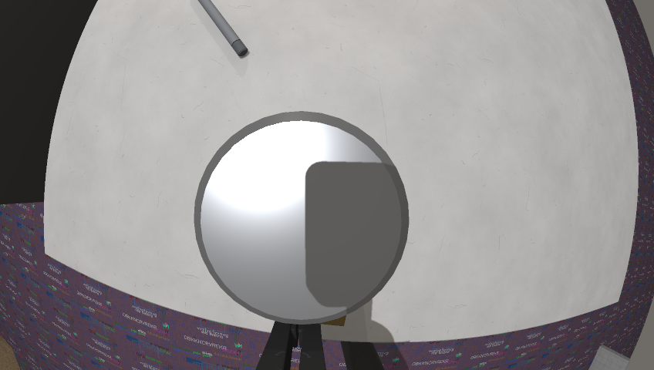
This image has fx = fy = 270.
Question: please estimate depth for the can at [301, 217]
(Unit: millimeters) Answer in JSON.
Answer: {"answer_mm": 72}

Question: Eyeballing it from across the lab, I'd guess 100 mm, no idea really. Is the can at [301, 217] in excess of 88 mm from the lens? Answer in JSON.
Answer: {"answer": false}

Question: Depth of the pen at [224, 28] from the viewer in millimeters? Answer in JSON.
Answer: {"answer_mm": 180}

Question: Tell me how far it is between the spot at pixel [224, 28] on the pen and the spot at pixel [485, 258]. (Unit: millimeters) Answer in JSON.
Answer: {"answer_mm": 301}

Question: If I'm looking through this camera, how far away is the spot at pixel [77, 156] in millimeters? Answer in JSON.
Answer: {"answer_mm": 177}

